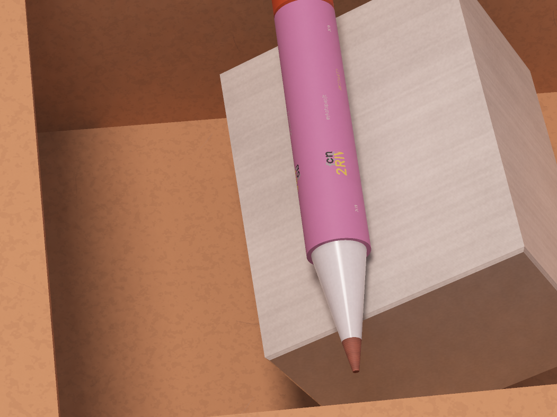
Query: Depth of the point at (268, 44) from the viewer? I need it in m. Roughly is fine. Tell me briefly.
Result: Roughly 0.57 m.
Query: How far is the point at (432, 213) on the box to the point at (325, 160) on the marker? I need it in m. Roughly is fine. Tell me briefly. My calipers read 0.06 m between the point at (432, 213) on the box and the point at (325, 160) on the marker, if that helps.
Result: It comes to 0.06 m.
